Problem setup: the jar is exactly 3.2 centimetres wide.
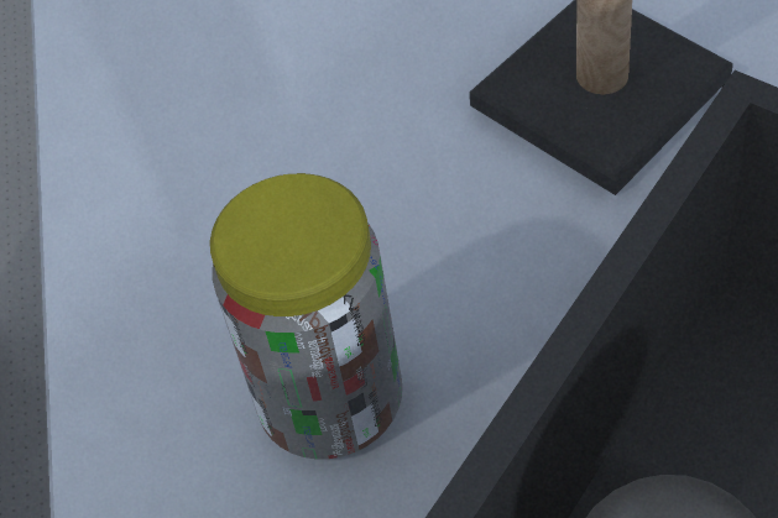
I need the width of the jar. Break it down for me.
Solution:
Real size = 3.2 cm (from the question)
There's nothing to calculate: the width is 3.2 cm.
